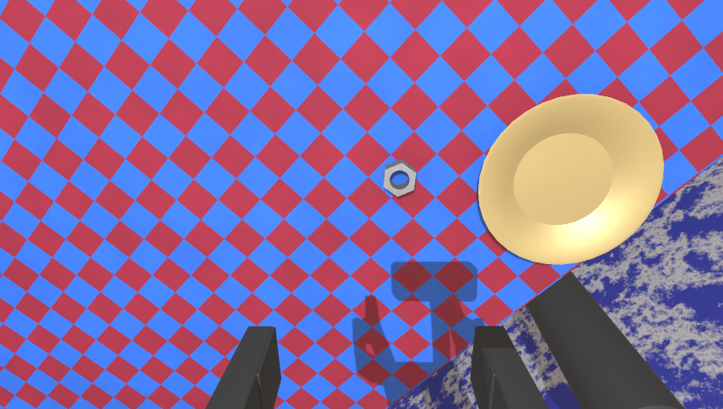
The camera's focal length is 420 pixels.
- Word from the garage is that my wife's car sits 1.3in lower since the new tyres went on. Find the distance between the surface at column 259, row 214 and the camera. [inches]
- approx. 15in
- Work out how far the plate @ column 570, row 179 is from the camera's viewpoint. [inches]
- approx. 13.7in
